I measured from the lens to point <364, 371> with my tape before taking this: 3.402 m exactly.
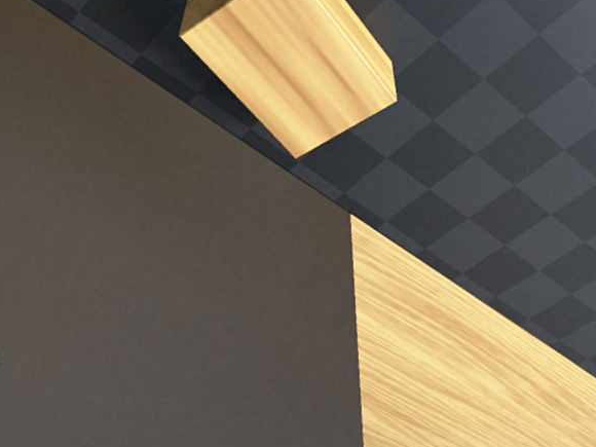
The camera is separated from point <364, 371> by 3.402 m.
